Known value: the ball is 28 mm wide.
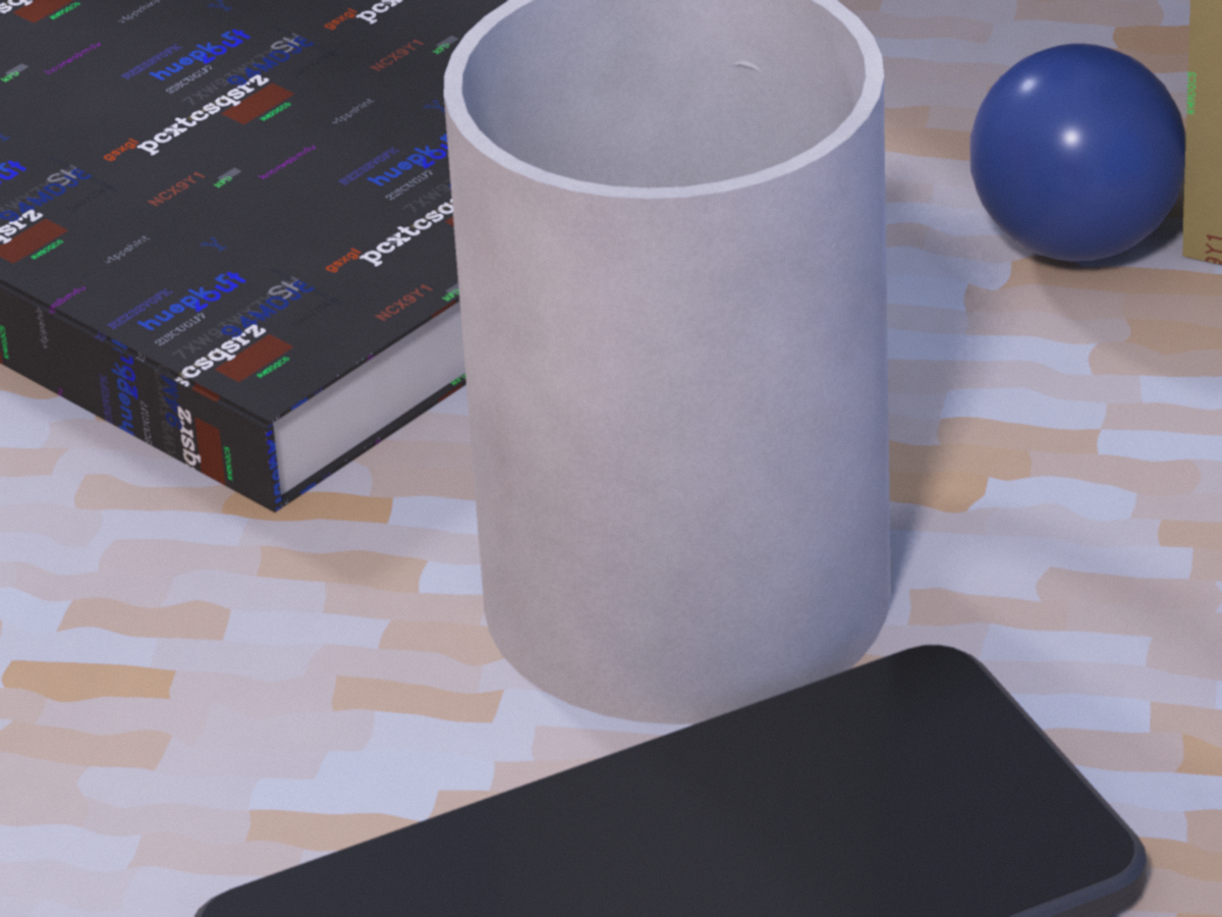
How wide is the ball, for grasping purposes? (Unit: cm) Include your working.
Physical span ≈ 2.8 cm (your figure)
So the width is 2.8 cm.
